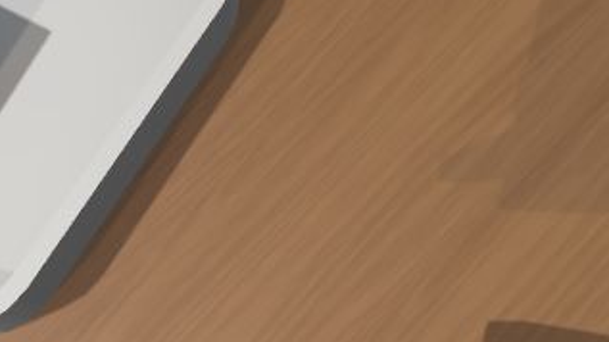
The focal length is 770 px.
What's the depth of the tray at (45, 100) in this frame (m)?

0.22 meters

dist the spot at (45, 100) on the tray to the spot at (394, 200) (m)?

0.1 meters

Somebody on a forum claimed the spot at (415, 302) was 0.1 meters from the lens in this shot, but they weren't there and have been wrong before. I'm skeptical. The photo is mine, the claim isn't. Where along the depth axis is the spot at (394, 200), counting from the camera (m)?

0.22 meters

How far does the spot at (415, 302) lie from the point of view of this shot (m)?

0.21 meters

